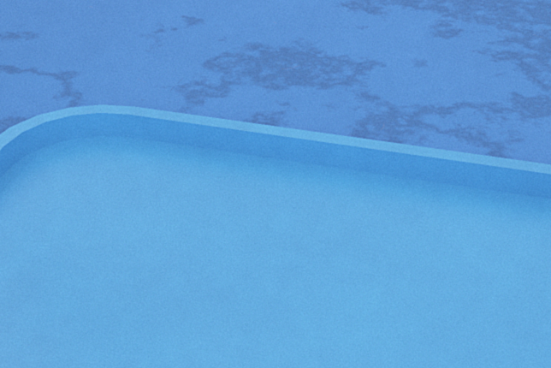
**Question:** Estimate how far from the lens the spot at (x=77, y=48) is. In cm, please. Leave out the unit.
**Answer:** 53.1

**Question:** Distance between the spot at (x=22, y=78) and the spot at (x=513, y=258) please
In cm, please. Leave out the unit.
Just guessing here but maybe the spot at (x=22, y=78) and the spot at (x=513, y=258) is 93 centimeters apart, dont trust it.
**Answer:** 25.5

